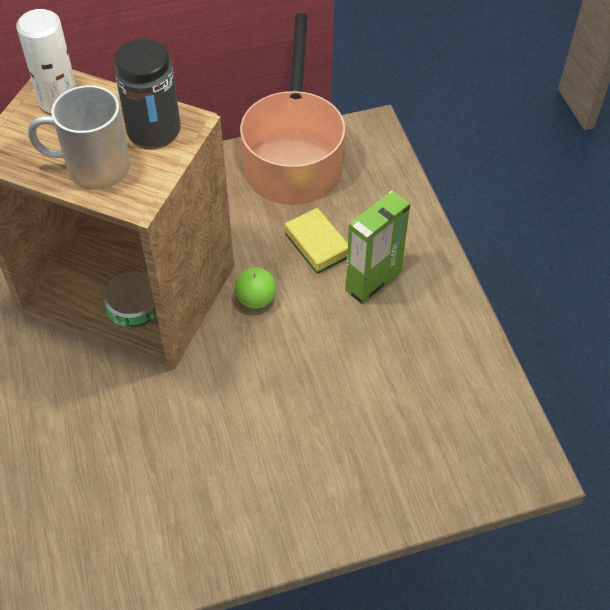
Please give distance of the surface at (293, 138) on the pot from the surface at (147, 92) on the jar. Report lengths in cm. 56
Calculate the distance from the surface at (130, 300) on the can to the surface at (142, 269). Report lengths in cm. 9
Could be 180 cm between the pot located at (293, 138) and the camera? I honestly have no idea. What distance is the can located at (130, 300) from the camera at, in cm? 150
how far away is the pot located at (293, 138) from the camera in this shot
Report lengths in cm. 175
